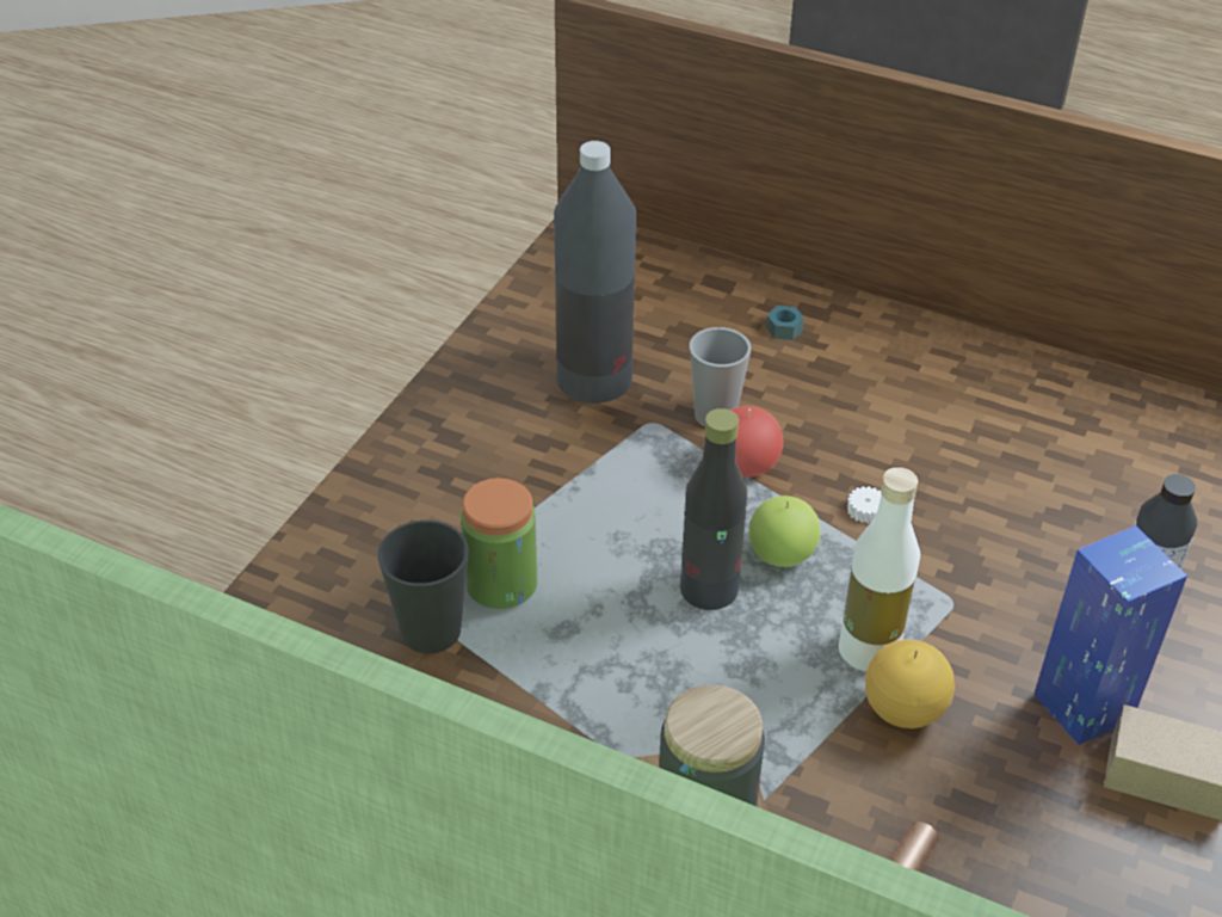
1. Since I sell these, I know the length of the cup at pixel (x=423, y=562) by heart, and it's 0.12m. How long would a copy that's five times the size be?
0.6m
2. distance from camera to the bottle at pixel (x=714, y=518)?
1.45m
